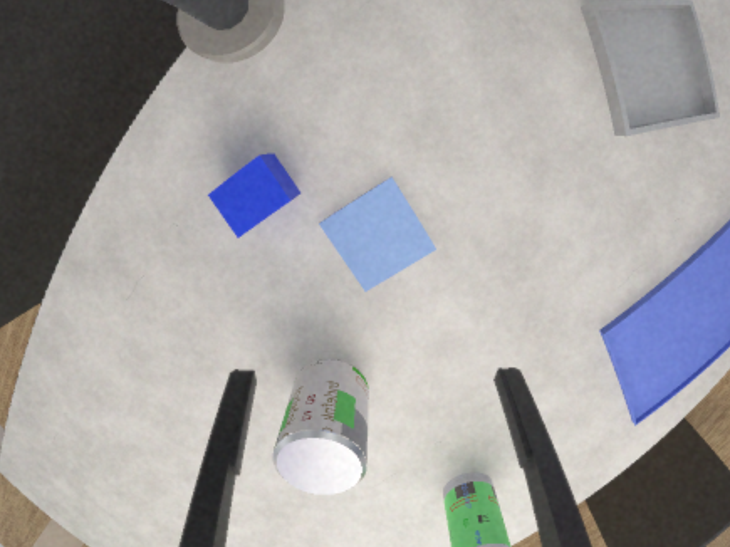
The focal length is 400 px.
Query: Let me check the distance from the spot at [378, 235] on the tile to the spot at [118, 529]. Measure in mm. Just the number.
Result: 692
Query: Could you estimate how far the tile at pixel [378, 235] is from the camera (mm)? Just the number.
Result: 327
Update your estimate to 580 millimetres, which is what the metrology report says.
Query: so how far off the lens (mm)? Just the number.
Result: 580
